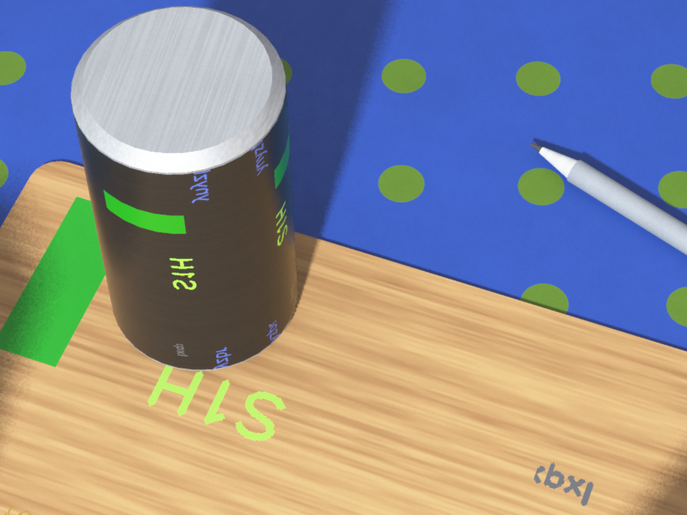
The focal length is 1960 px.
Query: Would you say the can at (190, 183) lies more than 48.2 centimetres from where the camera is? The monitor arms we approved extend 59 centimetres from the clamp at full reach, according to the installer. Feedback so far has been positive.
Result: Yes.
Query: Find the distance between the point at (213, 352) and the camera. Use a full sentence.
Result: The camera sees the point at (213, 352) at a depth of 66.7 centimetres.
